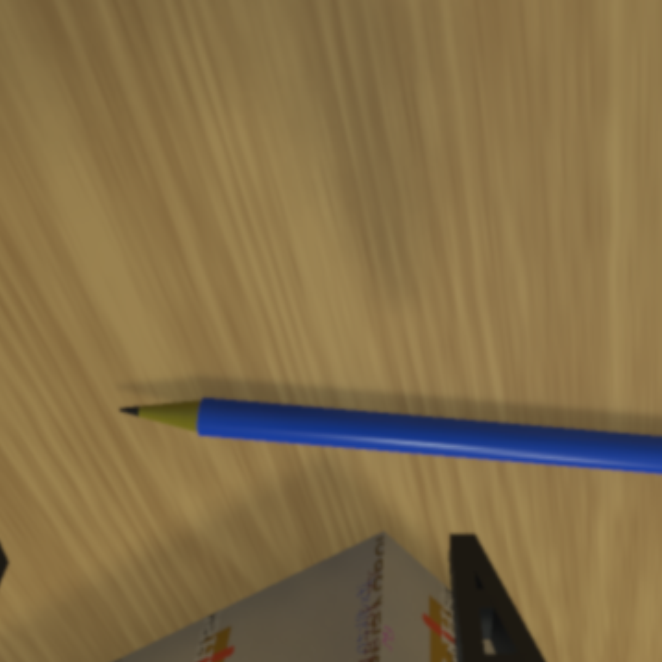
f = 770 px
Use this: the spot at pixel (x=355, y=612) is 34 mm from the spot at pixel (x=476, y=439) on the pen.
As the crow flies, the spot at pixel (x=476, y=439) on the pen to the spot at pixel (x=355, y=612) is 34 mm.
